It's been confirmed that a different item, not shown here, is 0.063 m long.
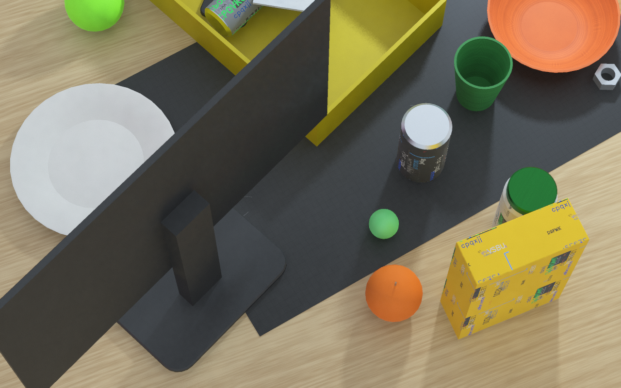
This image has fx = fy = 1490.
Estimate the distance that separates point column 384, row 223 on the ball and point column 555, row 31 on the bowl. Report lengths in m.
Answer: ~0.4 m
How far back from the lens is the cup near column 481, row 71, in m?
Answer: ~2.08 m
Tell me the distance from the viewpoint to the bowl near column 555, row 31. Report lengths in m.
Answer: ~2.12 m
